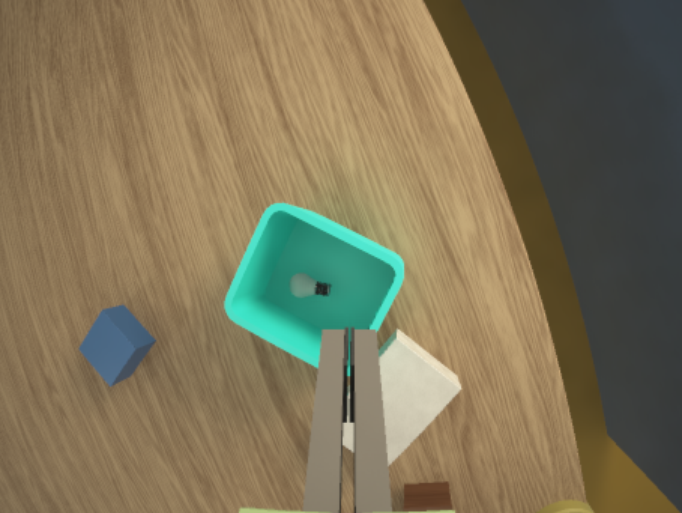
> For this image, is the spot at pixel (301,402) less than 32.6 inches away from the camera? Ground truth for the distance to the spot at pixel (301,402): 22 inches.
Yes
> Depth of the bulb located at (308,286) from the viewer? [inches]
About 20.5 inches
